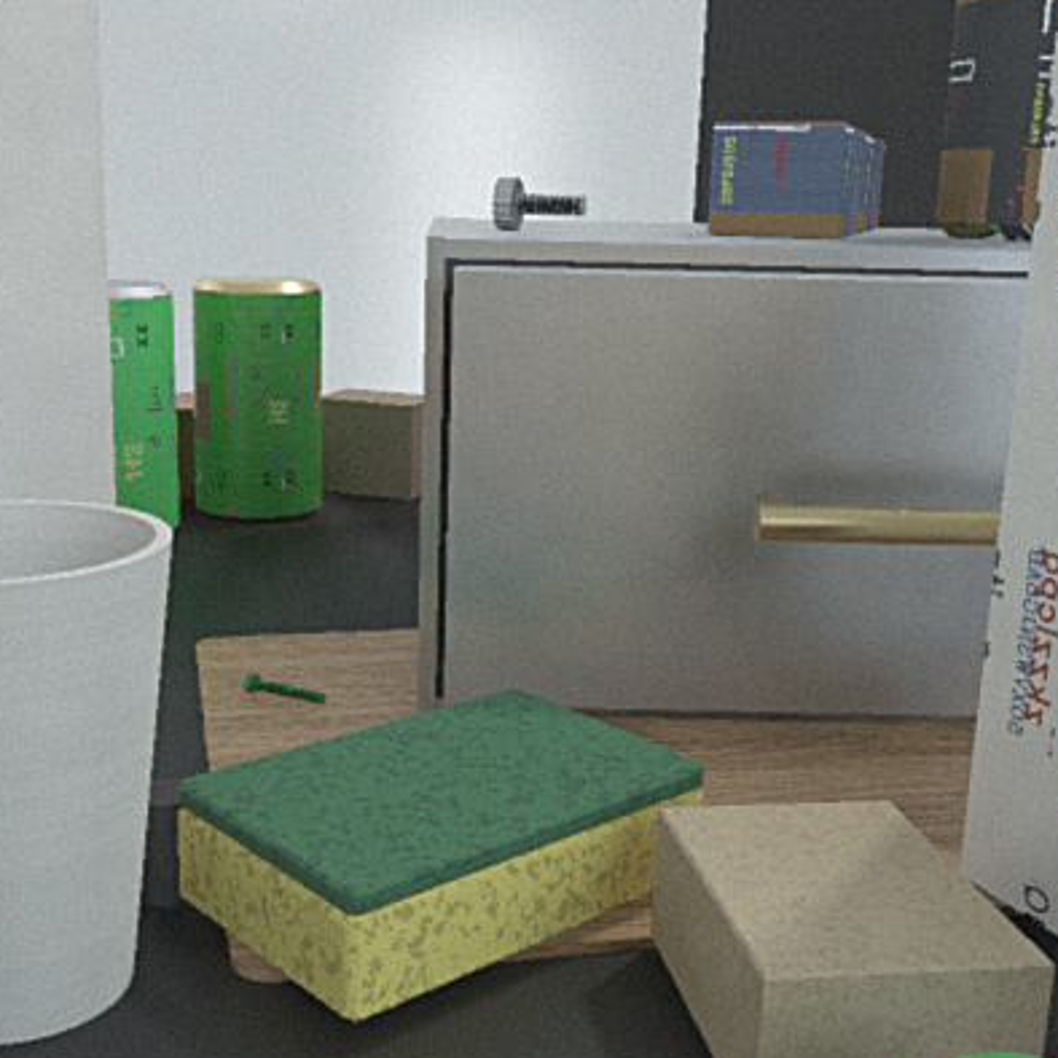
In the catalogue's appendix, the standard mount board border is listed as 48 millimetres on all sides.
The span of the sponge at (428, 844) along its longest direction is 122 millimetres.
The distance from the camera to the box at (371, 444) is 800 millimetres.
